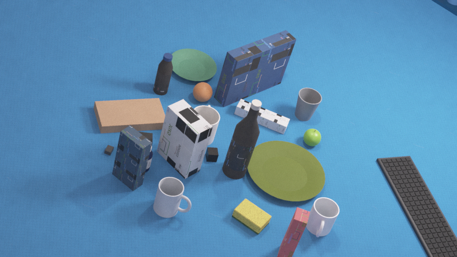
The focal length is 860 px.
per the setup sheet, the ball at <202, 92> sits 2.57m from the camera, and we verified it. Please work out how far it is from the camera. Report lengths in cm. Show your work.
Distance: about 257.0 cm (your figure)
There's nothing to calculate: the depth is 257.0 cm.
